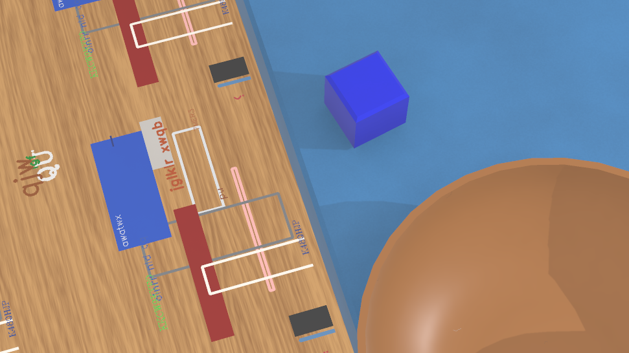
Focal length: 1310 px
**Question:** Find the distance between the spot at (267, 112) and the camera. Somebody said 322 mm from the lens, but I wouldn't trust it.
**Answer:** around 1330 mm

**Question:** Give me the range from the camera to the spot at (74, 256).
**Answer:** around 1258 mm

